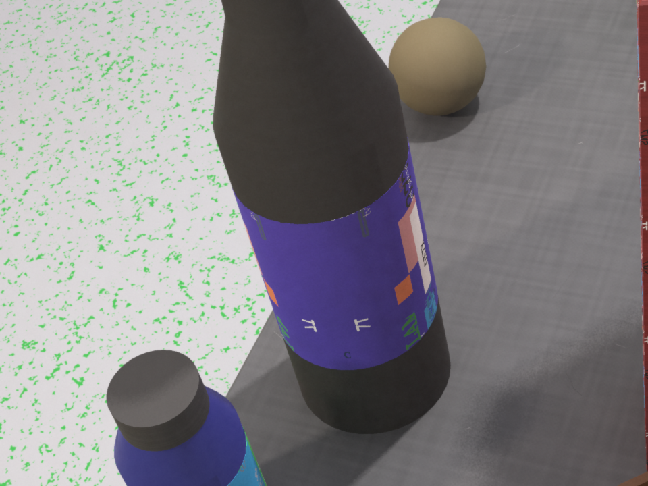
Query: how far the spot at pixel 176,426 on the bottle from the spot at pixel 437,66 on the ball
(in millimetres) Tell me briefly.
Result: About 239 mm apart.
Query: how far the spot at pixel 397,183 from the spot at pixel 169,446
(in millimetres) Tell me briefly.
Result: approx 109 mm
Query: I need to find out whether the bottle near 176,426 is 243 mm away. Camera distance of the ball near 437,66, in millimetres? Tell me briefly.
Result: Its depth is about 565 mm.
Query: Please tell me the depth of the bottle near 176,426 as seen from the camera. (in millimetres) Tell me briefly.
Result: Close to 392 mm.
